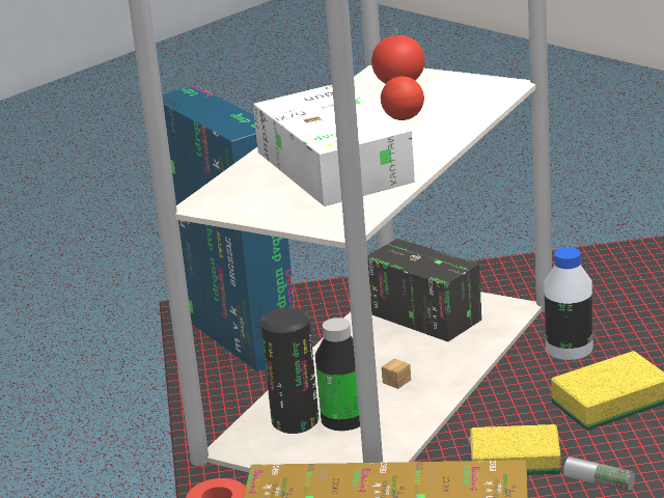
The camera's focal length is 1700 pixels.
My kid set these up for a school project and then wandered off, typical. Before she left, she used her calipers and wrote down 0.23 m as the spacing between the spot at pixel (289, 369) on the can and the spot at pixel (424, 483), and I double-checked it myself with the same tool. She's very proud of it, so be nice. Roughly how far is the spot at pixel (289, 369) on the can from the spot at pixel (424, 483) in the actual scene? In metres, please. 0.23 m
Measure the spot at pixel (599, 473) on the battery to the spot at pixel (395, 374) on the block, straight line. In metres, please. 0.29 m
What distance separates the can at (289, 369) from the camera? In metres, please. 1.8 m
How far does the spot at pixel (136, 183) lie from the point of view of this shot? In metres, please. 4.6 m
